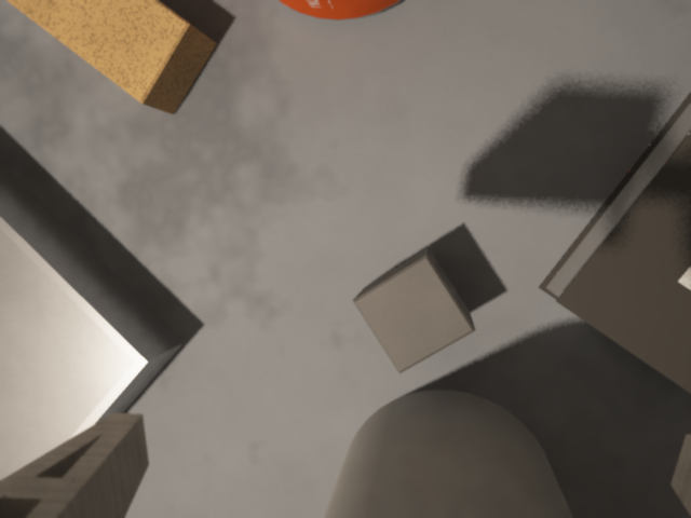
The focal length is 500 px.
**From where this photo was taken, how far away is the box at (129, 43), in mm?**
182

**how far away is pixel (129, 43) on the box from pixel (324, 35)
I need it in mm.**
72

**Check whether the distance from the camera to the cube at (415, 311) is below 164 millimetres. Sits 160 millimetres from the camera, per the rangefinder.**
yes

